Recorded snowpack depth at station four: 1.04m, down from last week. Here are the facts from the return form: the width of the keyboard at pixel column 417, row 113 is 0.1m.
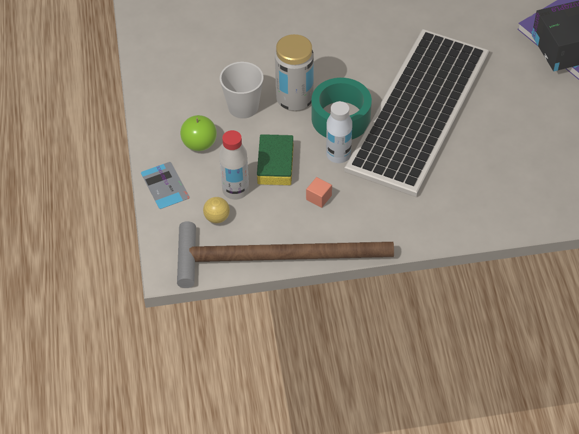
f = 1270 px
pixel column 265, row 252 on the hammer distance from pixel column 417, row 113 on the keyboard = 0.3m.
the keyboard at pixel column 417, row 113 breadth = 0.1m.
